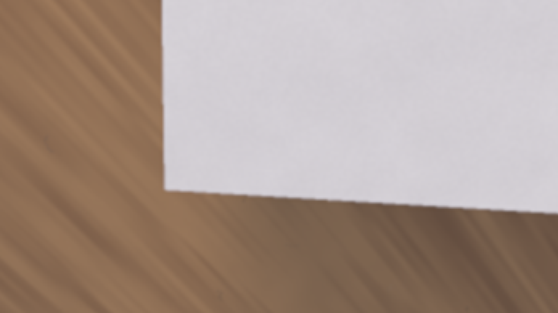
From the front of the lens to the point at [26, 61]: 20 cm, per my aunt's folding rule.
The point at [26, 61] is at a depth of 20 cm.
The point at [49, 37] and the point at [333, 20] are 9.9 cm apart.
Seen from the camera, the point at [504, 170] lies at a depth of 13.7 cm.
